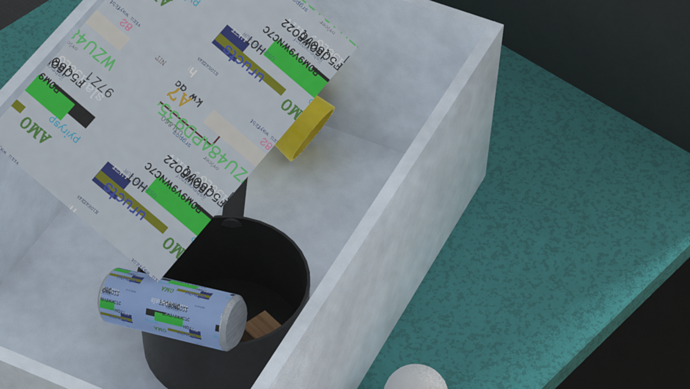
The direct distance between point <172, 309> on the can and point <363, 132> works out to 0.44 m.
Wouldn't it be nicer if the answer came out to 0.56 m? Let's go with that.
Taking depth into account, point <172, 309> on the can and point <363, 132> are 0.44 m apart.
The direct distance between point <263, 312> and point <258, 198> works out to 0.2 m.
